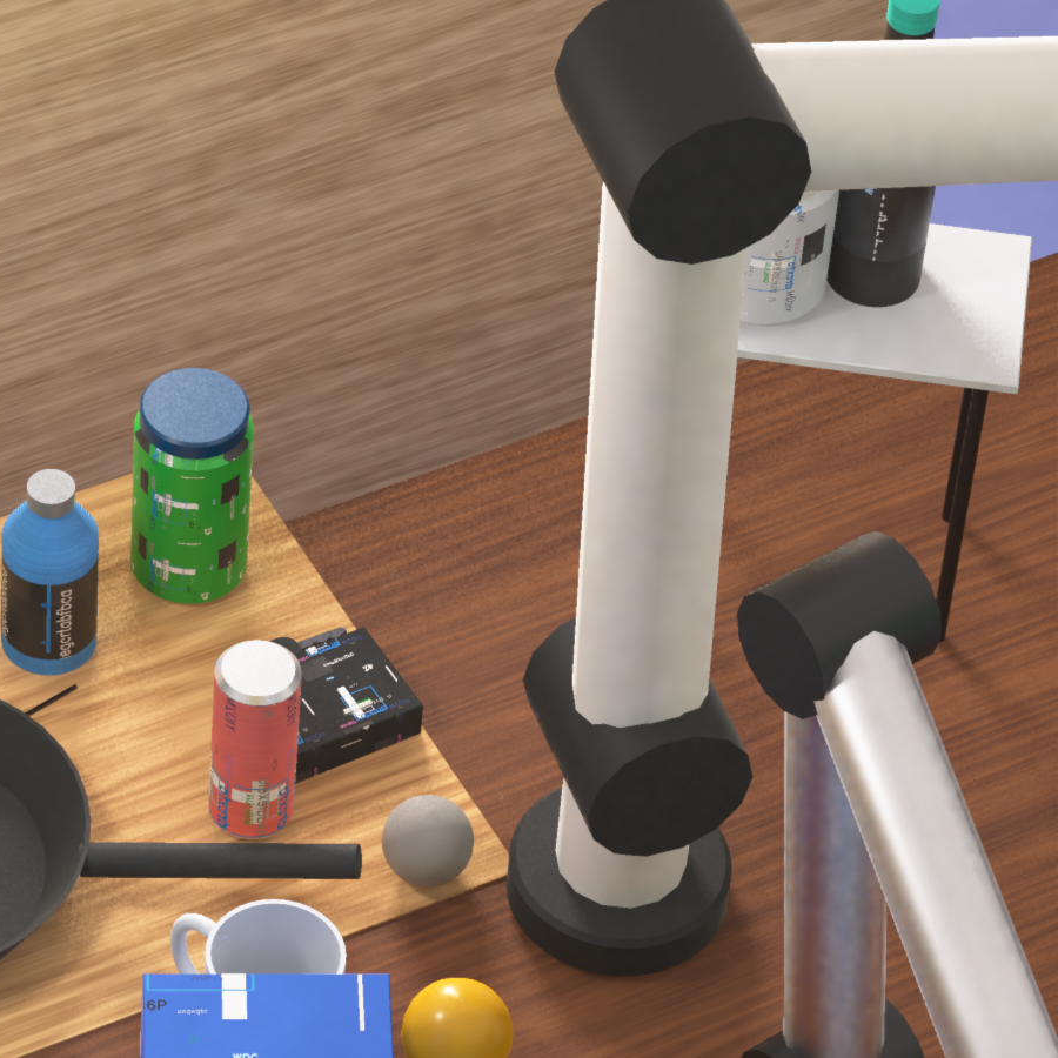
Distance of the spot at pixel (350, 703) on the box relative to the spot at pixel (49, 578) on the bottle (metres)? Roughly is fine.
About 0.2 m.
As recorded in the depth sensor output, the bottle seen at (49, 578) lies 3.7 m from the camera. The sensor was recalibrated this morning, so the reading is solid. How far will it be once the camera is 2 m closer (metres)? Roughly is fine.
1.7 m.
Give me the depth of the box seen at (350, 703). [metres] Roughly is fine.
About 3.7 m.
